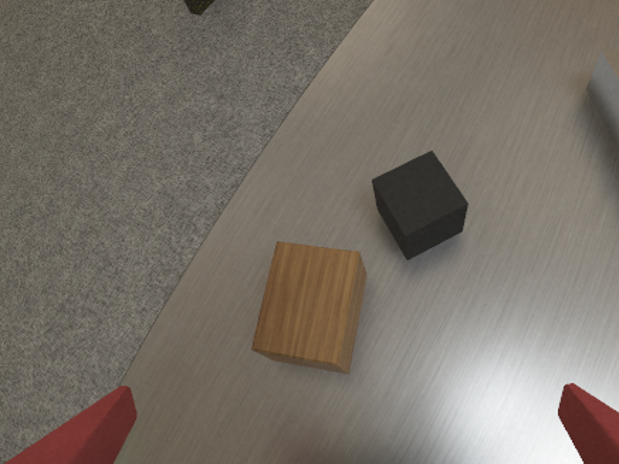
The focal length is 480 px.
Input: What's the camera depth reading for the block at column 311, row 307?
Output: Approximately 6.6 inches
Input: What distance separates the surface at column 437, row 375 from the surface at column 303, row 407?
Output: Approximately 2.1 inches
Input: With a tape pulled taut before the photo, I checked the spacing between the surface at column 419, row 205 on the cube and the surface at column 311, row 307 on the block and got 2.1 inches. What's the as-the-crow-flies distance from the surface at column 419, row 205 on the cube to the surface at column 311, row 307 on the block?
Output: 2.1 inches
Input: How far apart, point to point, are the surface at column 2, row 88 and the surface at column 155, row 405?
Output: Approximately 89.5 inches
